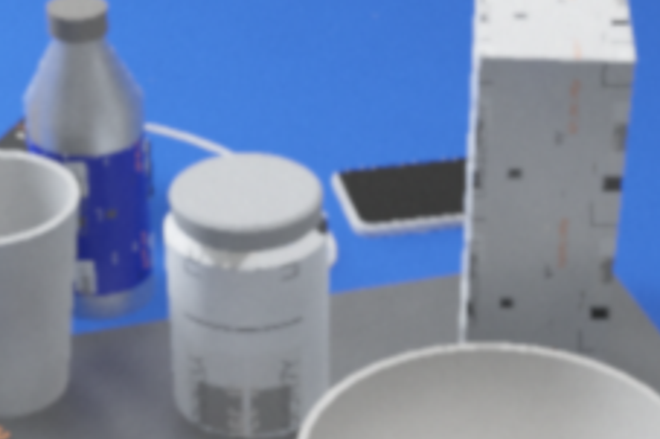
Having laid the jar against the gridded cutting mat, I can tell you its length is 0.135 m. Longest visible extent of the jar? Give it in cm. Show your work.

True size = 13.5 cm, as given
No estimate is needed, so the answer is 13.5 cm.
